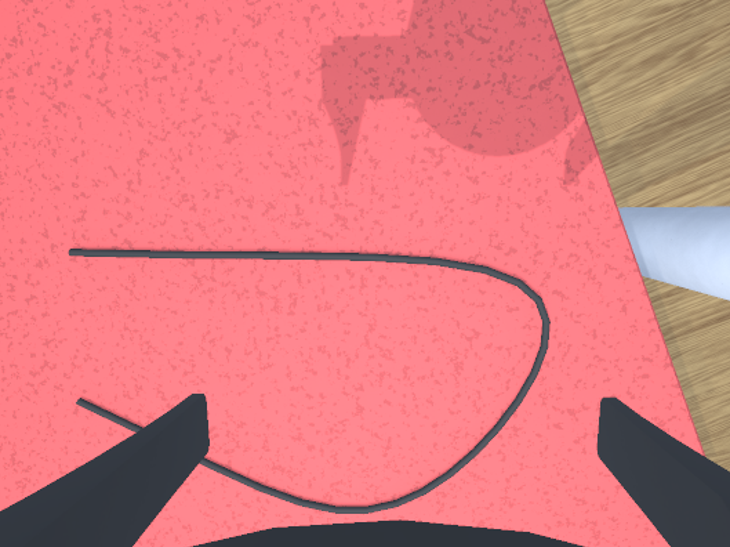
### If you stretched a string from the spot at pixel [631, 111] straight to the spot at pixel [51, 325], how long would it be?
Roughly 120.5 centimeters in a straight line.

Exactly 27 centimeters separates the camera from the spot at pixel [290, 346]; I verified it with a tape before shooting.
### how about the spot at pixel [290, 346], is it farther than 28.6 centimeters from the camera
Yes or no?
no

